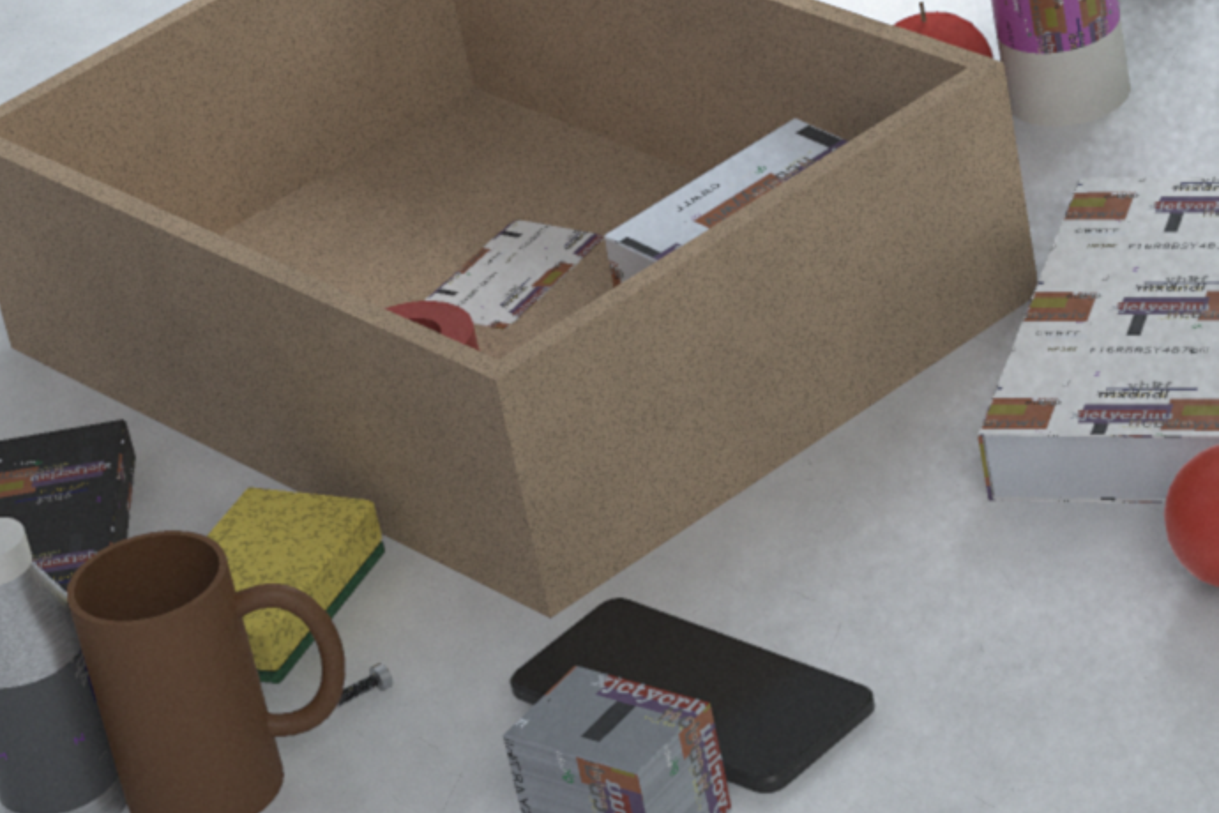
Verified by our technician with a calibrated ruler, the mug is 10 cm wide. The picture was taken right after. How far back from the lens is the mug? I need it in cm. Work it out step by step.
Real span = 10.0 cm (given)
Endpoints: (100, 707), (339, 637)
Apparent span = sqrt((339 - 100)^2 + (707 - 637)^2) = 249 px
Focal length: about 4730 px
Distance from the camera = focal length * real span / apparent span = 4730 * 10.0 / 249 = 190.0 cm
